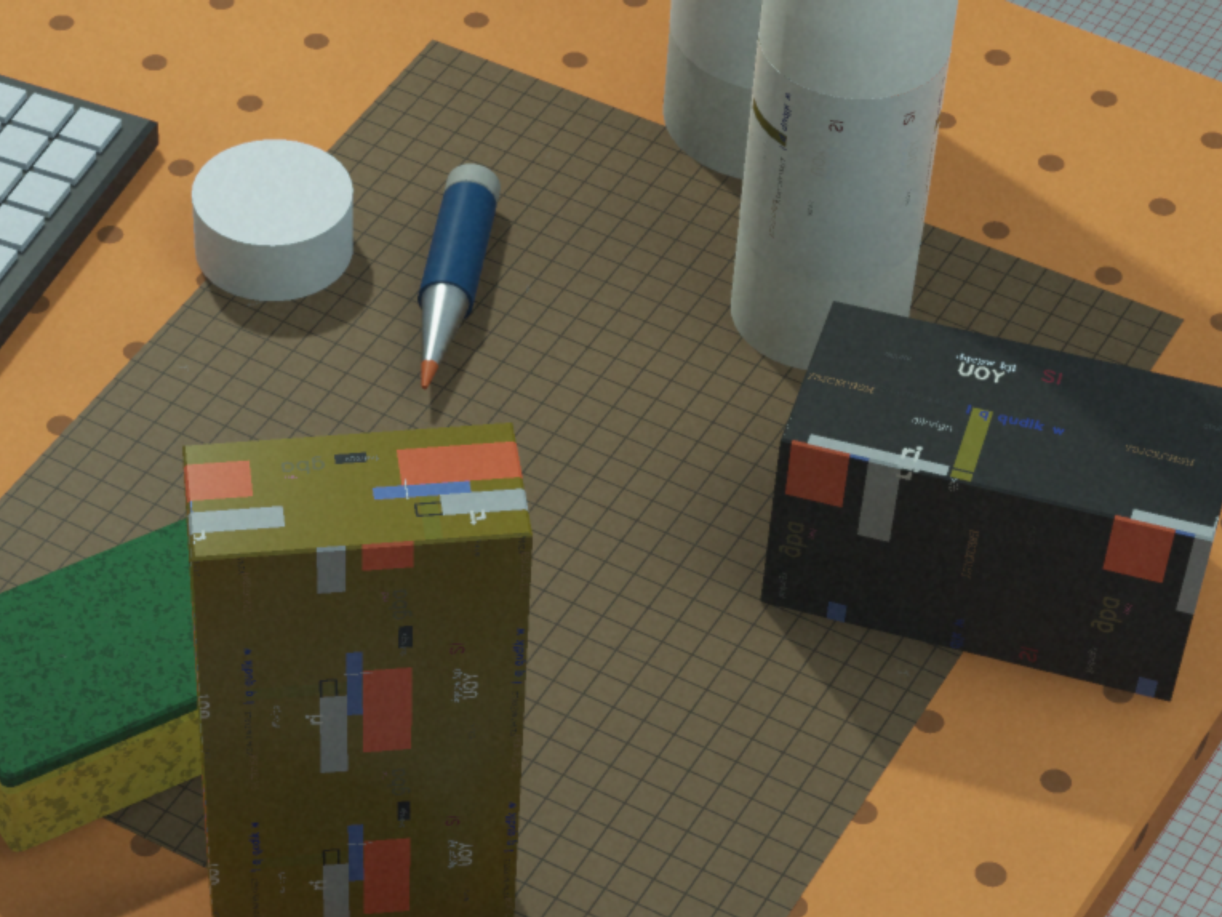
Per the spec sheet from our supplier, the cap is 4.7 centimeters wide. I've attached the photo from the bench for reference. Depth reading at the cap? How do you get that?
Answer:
Actual span = 4.7 cm (as stated)
Opposite edges: (194, 220), (352, 220)
Span in pixels = 352 - 194 = 158 px
Focal length: about 3450 px
Distance = focal length * actual span / span in pixels = 3450 * 4.7 / 158 = 102.6 cm
